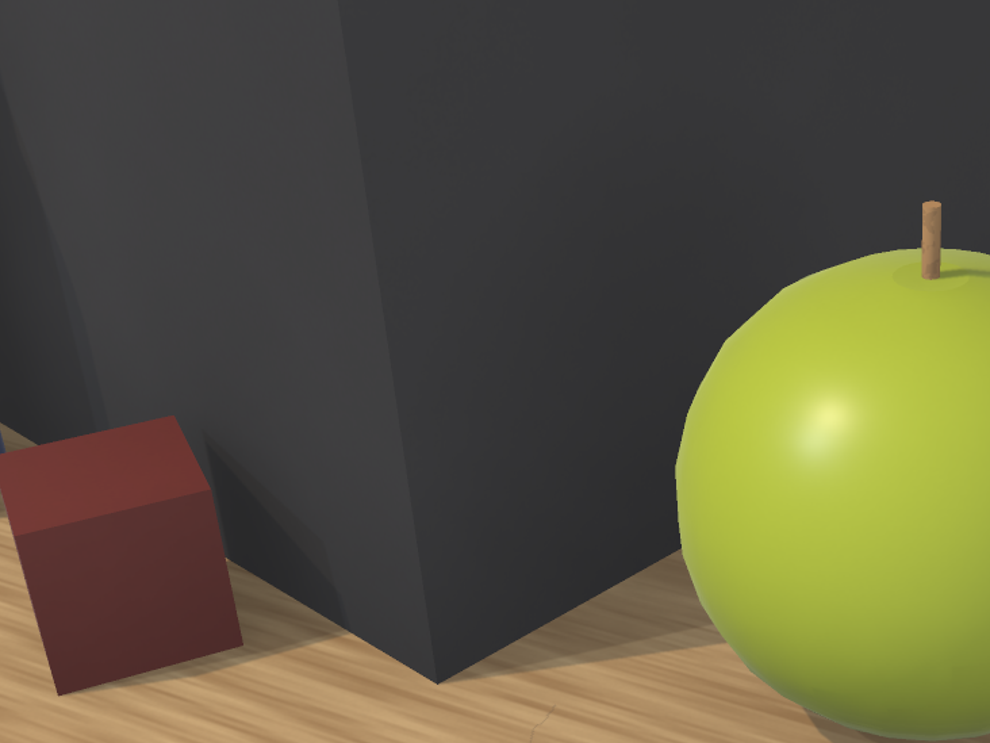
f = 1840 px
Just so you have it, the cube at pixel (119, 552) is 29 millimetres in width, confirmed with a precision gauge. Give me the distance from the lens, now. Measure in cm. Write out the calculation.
Real size = 2.9 cm (your figure)
Endpoints: (25, 576), (216, 523)
Apparent size = sqrt((216 - 25)^2 + (576 - 523)^2) = 198 px
Distance from the camera = focal length * real size / apparent size = 1840 * 2.9 / 198 = 26.9 cm
